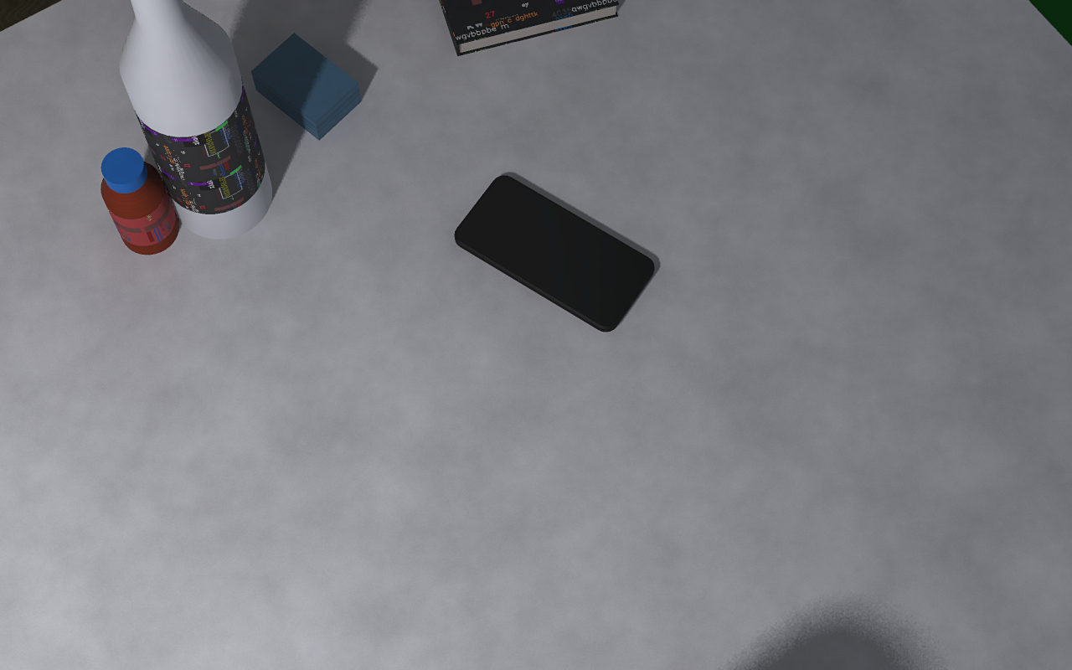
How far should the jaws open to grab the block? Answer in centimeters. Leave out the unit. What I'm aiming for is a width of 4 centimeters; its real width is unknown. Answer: 5
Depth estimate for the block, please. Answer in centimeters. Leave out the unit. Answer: 130
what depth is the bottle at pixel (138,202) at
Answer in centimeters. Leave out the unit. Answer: 120
